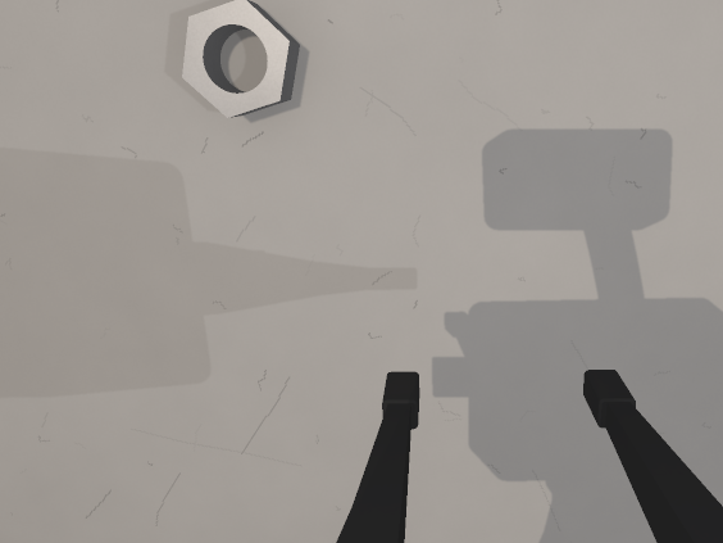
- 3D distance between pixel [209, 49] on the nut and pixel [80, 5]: 50 millimeters
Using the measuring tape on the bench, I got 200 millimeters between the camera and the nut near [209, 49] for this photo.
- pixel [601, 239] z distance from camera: 216 millimeters
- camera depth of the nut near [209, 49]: 200 millimeters
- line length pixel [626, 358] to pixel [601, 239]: 50 millimeters
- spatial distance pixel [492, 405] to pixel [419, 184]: 95 millimeters
